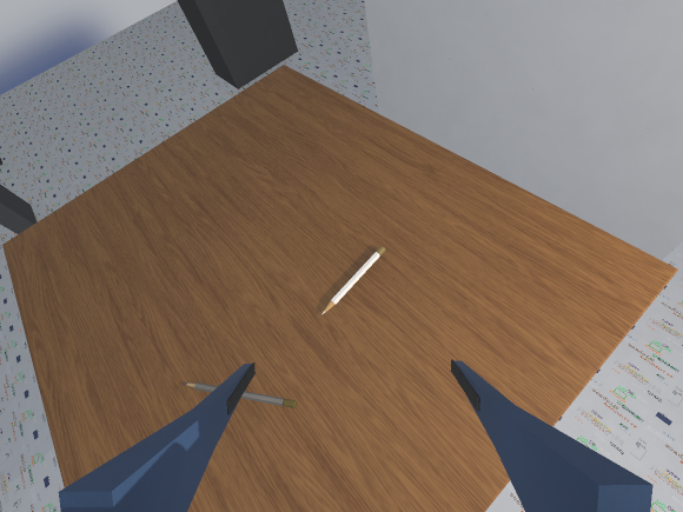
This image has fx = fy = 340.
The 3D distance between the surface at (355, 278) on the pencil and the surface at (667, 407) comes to 123.3 cm.
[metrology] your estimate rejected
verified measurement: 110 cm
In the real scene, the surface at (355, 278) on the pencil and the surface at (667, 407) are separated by 110 cm, point to point.
